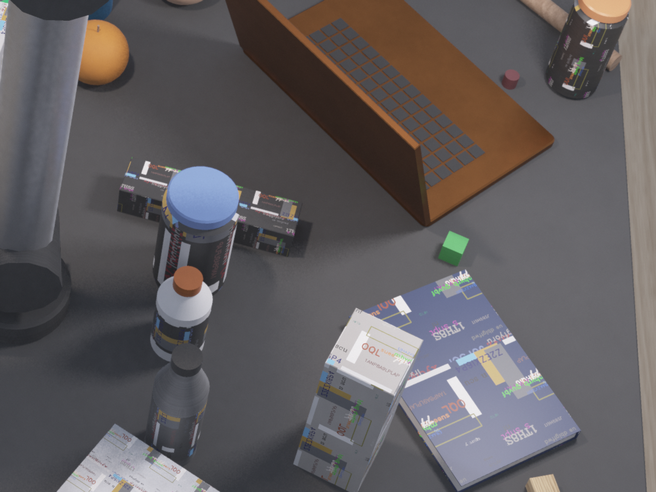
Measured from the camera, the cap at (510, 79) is 210 cm away.
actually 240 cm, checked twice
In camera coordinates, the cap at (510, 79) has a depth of 240 cm.
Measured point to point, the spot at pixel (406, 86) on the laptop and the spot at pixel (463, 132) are 11 cm apart.
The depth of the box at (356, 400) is 184 cm.
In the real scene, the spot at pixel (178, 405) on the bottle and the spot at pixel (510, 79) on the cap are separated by 81 cm, point to point.
